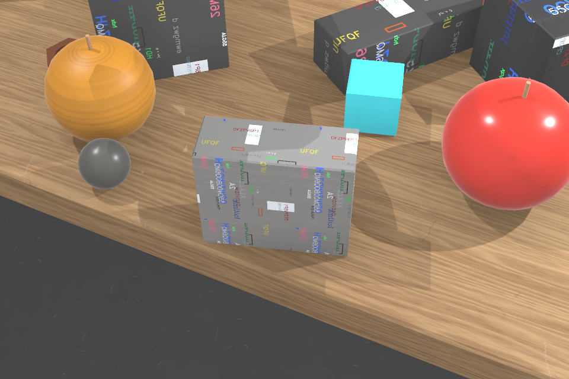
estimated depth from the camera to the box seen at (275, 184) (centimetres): 38.9
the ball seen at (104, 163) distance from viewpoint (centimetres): 44.1
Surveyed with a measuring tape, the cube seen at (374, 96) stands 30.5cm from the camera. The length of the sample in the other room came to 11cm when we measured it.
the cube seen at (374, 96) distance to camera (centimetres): 30.5
